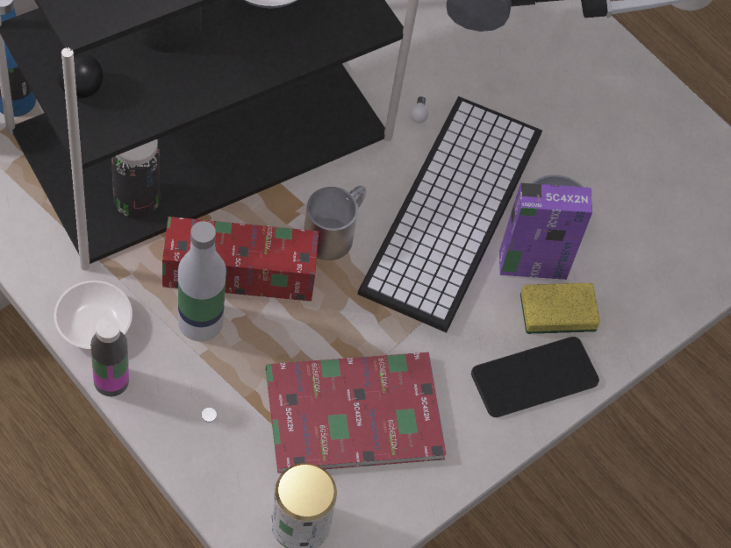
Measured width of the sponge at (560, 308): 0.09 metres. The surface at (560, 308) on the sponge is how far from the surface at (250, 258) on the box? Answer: 0.55 metres
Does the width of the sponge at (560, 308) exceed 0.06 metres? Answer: yep
